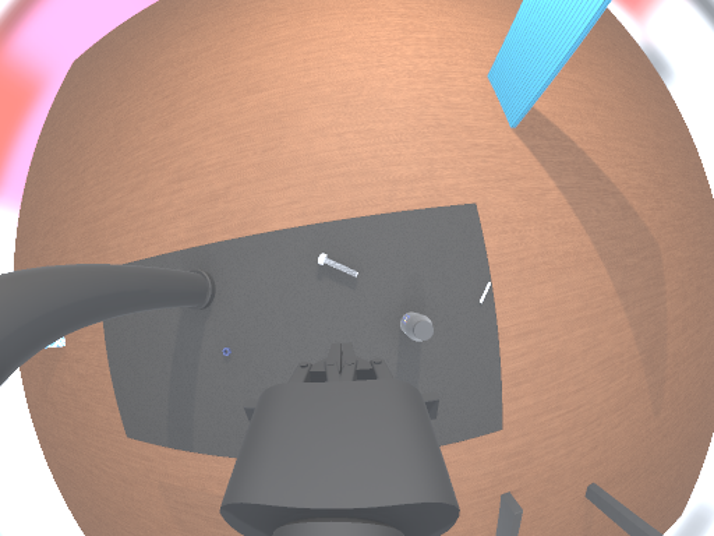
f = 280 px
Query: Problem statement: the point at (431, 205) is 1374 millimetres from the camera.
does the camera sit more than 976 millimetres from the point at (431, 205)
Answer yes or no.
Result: Yes.
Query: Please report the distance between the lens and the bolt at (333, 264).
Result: 529 millimetres.
